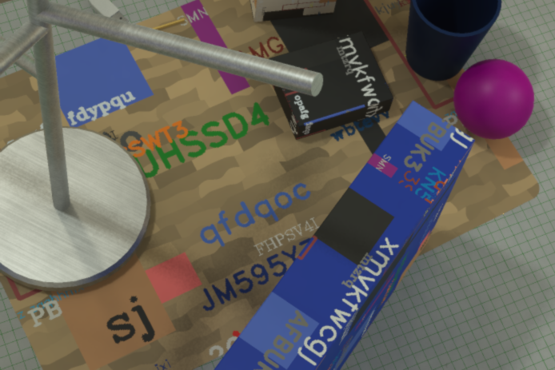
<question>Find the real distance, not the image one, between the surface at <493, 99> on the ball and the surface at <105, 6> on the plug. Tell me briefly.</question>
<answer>About 33.5cm apart.</answer>
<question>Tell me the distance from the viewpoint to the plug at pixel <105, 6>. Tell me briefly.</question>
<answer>About 119cm.</answer>
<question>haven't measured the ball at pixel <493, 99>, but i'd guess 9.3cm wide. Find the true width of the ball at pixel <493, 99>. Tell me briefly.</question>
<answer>I'd put it at 6.5cm.</answer>
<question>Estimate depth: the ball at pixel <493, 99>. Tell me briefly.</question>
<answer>It's about 114.1cm away.</answer>
